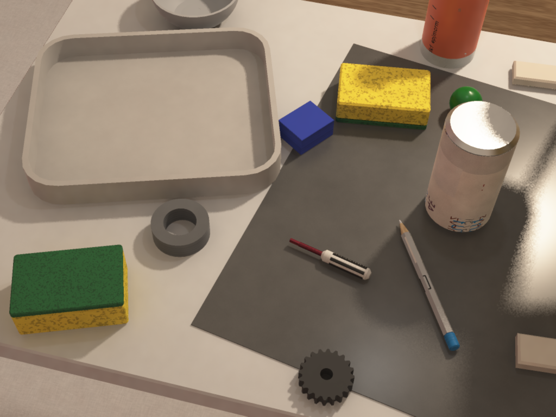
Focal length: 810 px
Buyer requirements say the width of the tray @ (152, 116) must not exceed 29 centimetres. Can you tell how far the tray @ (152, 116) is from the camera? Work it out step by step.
Actual size: about 25.8 cm
Endpoints: (27, 122), (276, 107)
Size in pixels = sqrt((276 - 27)^2 + (122 - 107)^2) = 249 px
Depth = focal length * actual size / size in pixels = 810 * 25.8 / 249 = 83.9 cm
